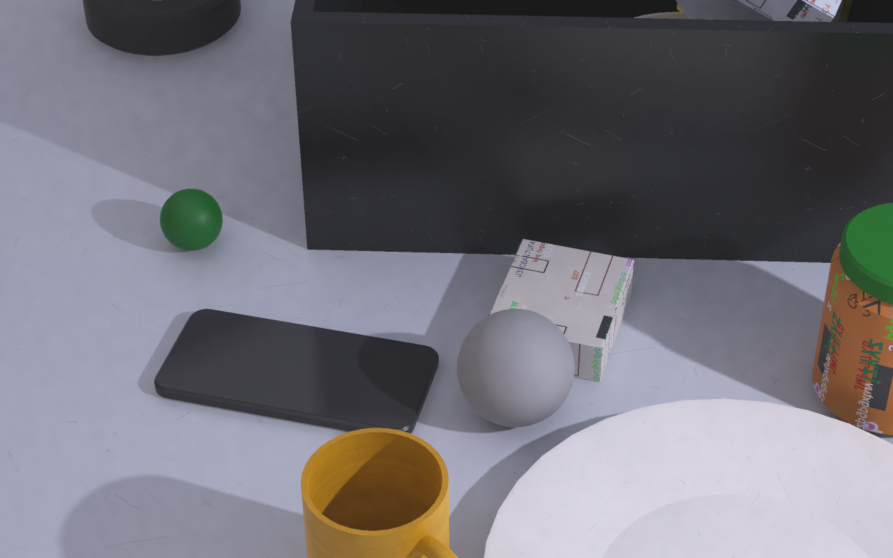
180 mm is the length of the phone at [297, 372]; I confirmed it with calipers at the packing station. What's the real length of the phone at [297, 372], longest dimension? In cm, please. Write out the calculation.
True span ≈ 18.0 cm (as stated)
No estimate is needed, so the answer is 18.0 cm.
